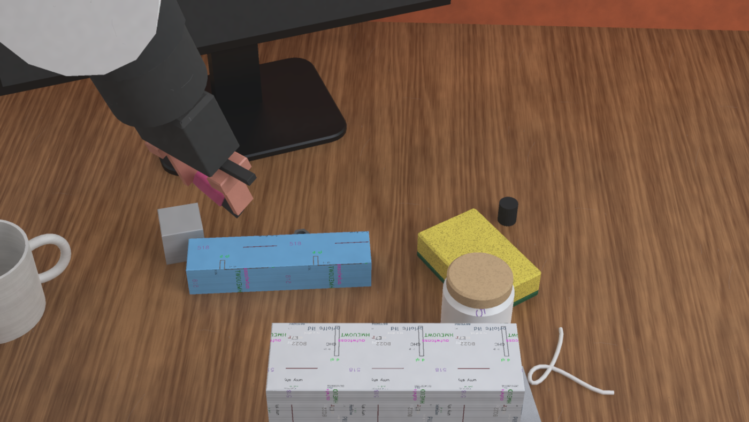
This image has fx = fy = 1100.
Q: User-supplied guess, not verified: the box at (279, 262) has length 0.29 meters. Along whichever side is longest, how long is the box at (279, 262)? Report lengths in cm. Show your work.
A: Depth ≈ 108.2 cm
Endpoints: (186, 266), (371, 258)
Apparent size = √((371 - 186)² + (266 - 258)²) = 185 px
Actual size = depth · apparent size / focal length = 108.2 · 185 / 1100 = 18.2 cm
